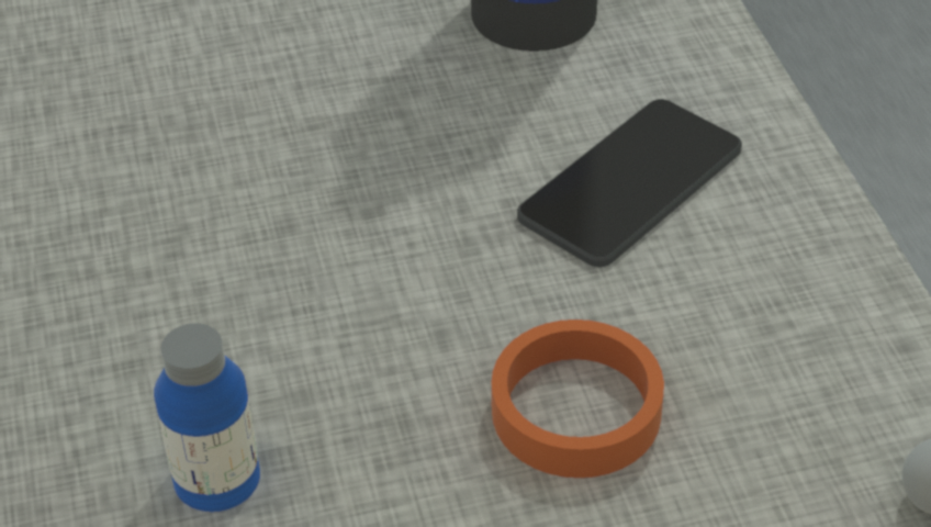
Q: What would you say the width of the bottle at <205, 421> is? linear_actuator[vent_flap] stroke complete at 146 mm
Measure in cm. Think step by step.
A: Distance ≈ 86.2 cm
Endpoints: (161, 426), (249, 408)
Span in pixels = √((249 - 161)² + (426 - 408)²) = 90 px
Focal length ≈ 1720 px
True span = distance × span in pixels / focal length = 86.2 × 90 / 1720 = 4.5 cm
